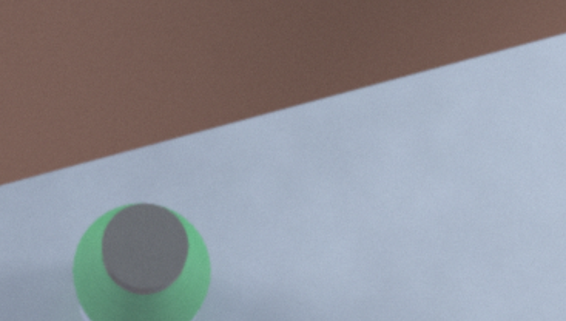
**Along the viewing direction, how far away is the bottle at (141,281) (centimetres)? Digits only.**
32

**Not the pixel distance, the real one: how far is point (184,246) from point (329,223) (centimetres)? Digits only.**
17

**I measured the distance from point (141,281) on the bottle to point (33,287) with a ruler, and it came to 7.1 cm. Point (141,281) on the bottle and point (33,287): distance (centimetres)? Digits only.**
7.1

